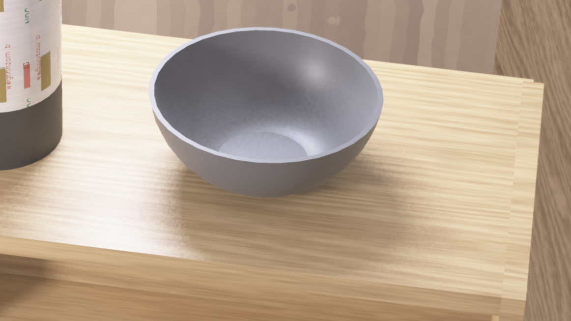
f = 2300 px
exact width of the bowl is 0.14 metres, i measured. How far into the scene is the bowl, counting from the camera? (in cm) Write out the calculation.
Actual size: about 14.0 cm (from the question)
Edge pixels: (152, 108), (379, 115)
Size in the image = sqrt((379 - 152)^2 + (115 - 108)^2) = 227 px
Depth = focal length * actual size / size in the image = 2300 * 14.0 / 227 = 141.9 cm
